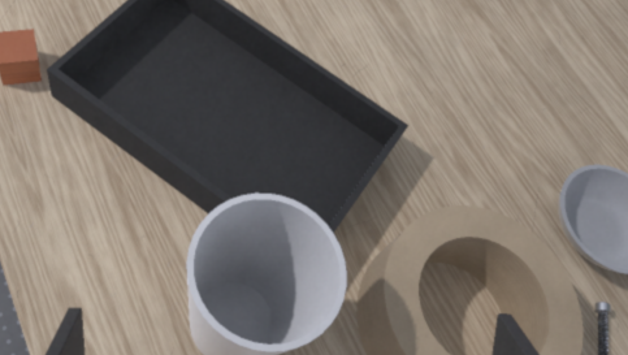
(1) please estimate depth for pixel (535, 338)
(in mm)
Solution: Around 392 mm
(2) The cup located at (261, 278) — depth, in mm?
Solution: Around 378 mm
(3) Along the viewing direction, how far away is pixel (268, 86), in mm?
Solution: Around 458 mm
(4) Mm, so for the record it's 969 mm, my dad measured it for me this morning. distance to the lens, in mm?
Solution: 969 mm
